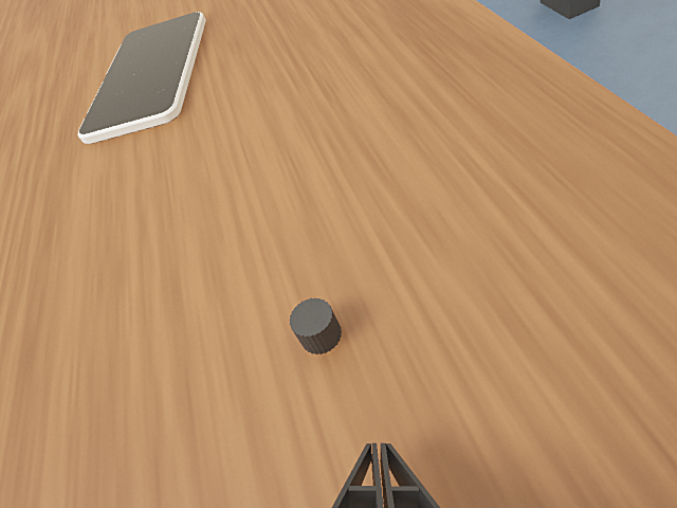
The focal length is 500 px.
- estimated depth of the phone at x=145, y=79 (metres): 0.37
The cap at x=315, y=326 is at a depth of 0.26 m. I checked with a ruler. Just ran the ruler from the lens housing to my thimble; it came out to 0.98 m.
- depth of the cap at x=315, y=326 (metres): 0.26
